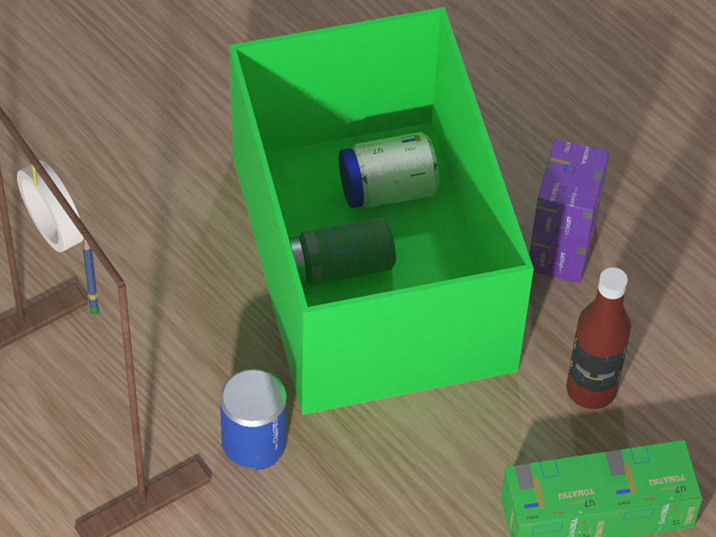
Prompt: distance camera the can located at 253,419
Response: 274 centimetres

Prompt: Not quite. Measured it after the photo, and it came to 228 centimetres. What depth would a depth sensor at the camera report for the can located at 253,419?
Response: 228 centimetres

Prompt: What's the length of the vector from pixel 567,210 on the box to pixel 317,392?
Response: 30 centimetres

